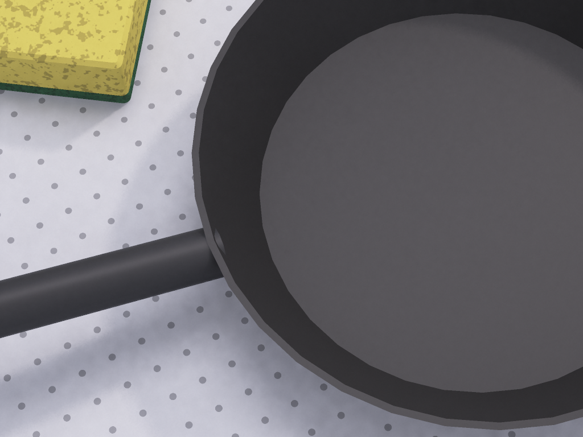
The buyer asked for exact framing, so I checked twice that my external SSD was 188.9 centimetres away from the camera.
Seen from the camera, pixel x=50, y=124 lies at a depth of 61.3 centimetres.
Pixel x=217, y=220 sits 55 centimetres from the camera.
